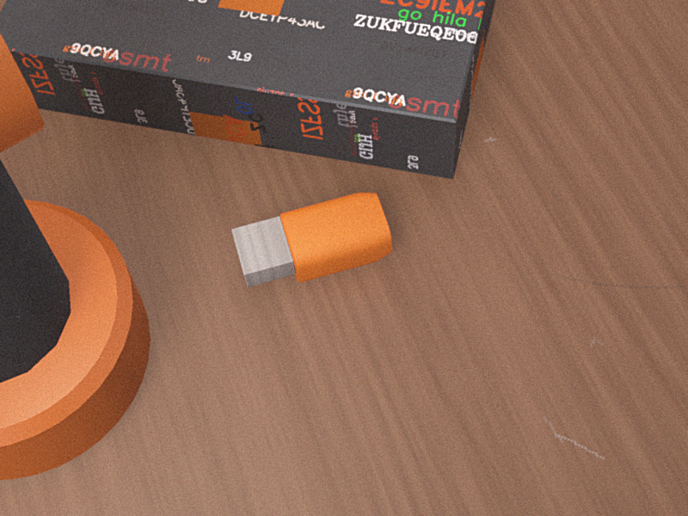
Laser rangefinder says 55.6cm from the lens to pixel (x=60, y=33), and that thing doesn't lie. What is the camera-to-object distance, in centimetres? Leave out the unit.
55.6
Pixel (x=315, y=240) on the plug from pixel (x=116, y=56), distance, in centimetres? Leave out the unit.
13.8
